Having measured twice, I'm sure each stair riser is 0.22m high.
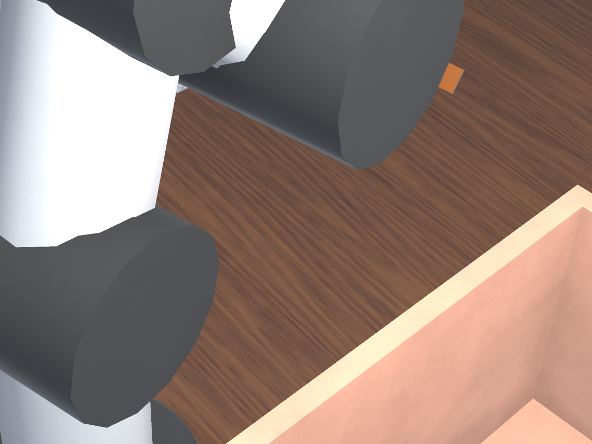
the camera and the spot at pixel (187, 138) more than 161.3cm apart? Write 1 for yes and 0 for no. 0
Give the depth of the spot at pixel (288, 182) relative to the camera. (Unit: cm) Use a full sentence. The distance from the camera to the spot at pixel (288, 182) is 98.9cm.
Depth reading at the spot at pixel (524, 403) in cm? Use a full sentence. Along the camera's viewing axis, the spot at pixel (524, 403) is 83cm out.
